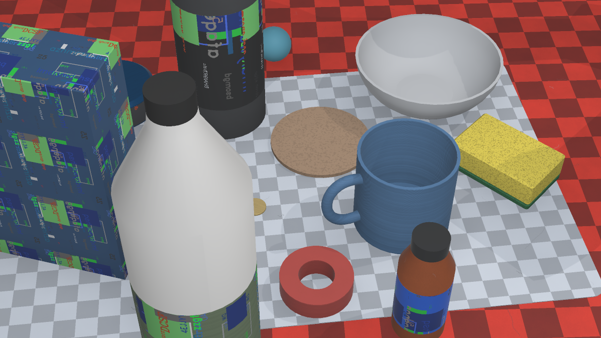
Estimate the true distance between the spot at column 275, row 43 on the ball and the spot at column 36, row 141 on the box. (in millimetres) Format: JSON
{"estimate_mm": 367}
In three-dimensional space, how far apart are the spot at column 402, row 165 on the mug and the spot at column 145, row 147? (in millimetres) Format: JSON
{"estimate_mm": 391}
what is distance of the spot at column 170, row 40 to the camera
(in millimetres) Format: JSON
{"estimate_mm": 1044}
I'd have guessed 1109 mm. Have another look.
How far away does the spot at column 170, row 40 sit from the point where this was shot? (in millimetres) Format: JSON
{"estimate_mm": 1044}
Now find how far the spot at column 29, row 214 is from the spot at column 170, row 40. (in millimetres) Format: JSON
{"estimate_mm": 351}
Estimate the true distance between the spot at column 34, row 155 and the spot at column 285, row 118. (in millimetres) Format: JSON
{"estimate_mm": 310}
